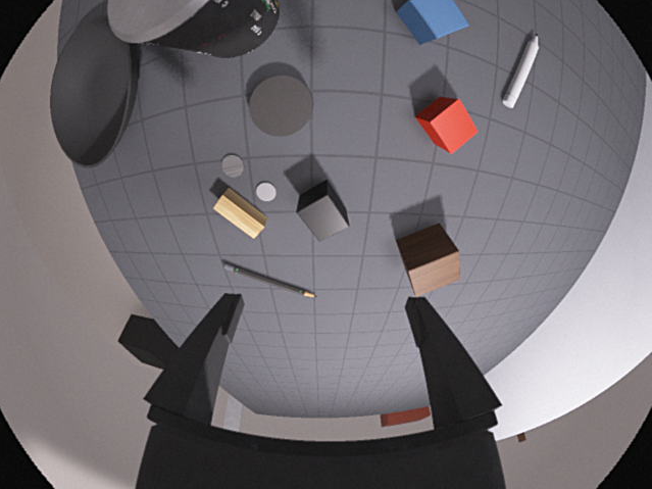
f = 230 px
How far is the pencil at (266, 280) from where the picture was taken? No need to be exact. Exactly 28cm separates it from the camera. The camera is 28cm from the pencil at (266, 280).
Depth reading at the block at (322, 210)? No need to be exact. 19cm from the camera.
